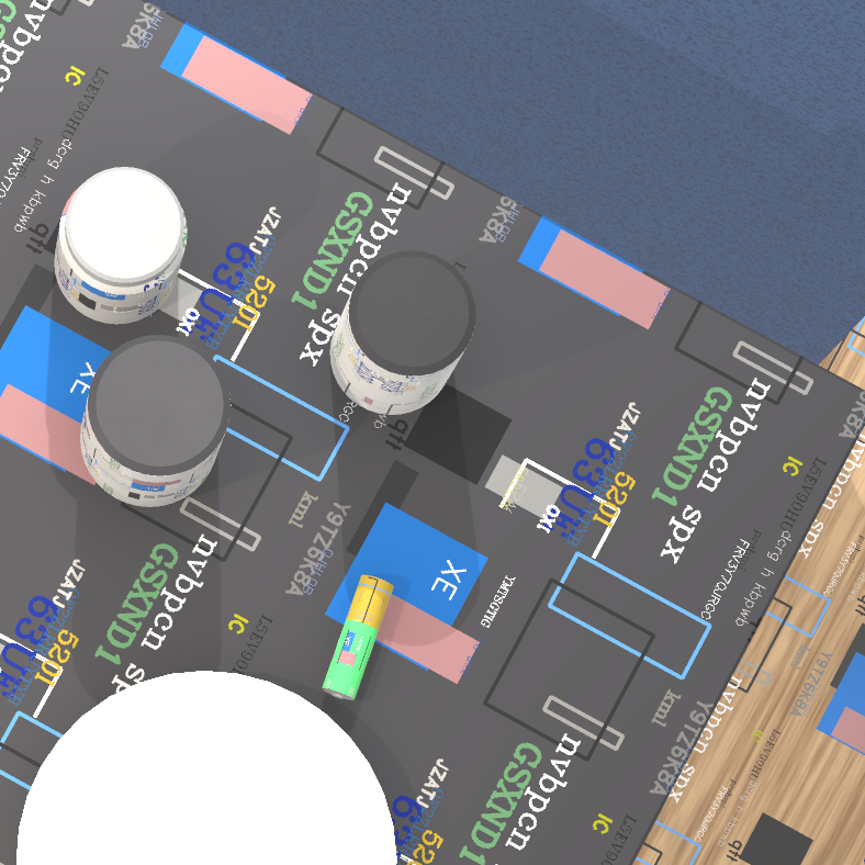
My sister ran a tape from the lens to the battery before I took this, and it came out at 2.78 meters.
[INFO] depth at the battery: 2.78 meters
